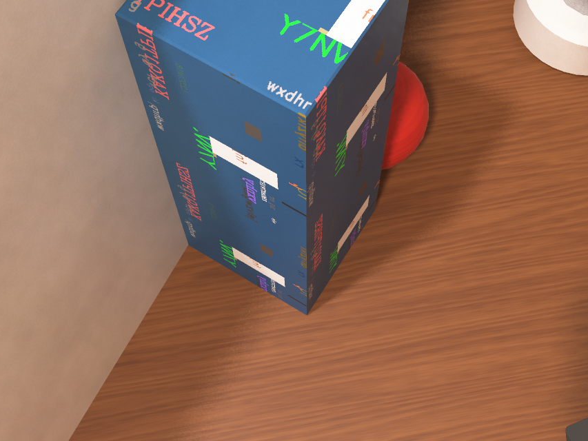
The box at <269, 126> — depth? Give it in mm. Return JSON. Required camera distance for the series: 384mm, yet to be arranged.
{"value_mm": 306}

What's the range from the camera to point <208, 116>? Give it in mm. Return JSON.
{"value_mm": 327}

